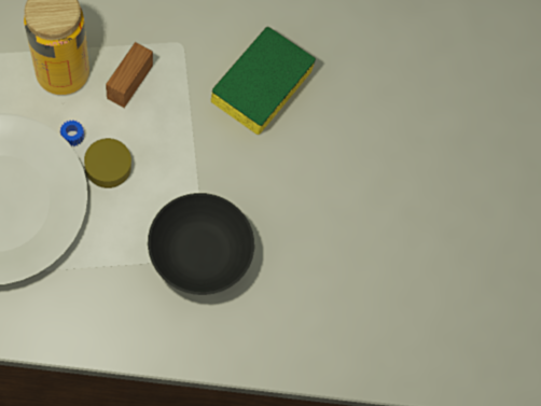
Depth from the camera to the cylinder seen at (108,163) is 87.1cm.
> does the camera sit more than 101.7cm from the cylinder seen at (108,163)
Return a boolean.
false
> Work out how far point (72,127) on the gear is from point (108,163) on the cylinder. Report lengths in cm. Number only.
5.3
